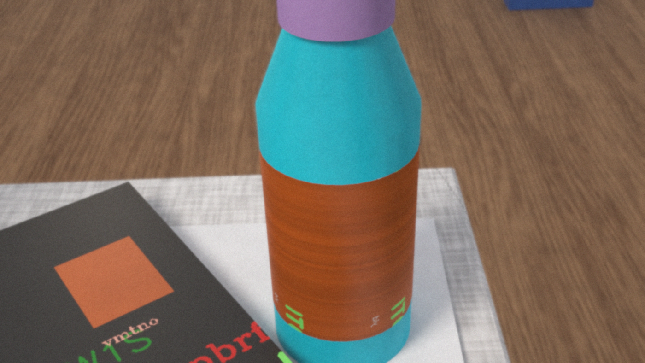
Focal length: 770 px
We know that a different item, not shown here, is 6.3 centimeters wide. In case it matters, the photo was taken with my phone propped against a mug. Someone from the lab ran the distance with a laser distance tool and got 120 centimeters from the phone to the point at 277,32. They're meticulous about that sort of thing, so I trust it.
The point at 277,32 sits 120 centimeters from the camera.
